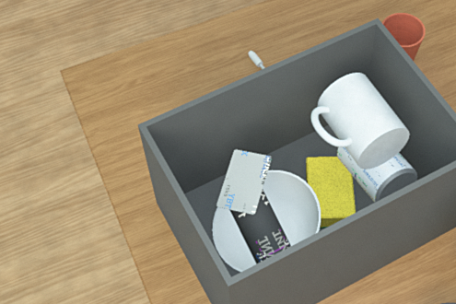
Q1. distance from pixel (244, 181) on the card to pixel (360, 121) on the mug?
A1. approx. 17.7 cm

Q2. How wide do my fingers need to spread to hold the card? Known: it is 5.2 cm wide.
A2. 5.2 cm

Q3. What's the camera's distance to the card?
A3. approx. 112.8 cm

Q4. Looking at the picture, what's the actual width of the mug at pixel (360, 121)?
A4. approx. 13.2 cm

